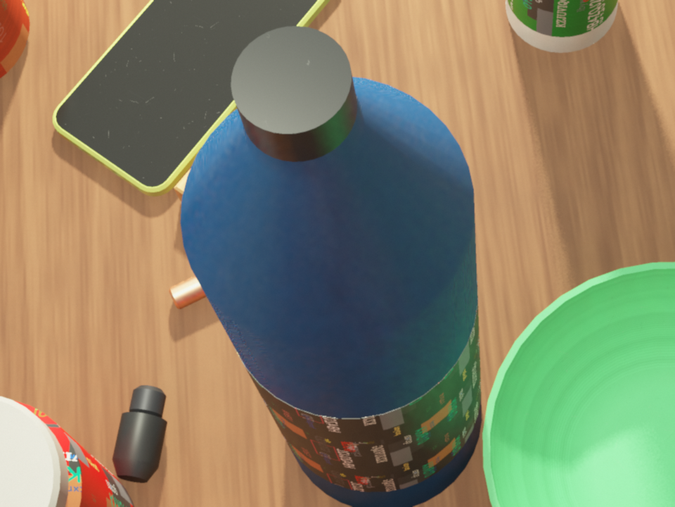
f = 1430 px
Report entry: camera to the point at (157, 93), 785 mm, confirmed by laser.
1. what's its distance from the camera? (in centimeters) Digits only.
78.5
